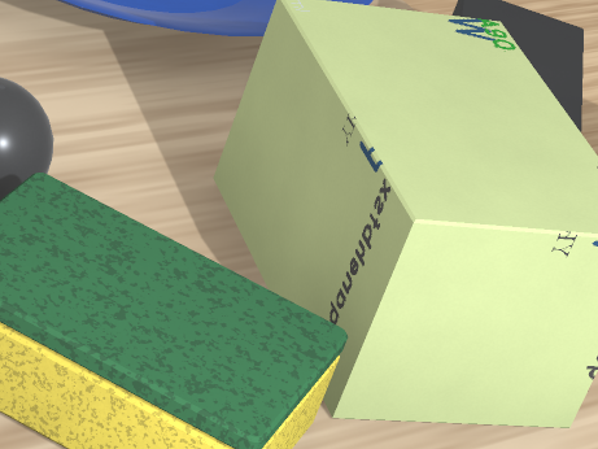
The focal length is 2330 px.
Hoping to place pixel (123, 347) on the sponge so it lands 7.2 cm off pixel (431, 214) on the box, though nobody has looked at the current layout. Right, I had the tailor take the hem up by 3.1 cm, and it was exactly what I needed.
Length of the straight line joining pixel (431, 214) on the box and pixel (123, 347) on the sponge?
~9.1 cm
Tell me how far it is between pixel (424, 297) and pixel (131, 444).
~9.4 cm
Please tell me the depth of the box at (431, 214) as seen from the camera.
~62 cm
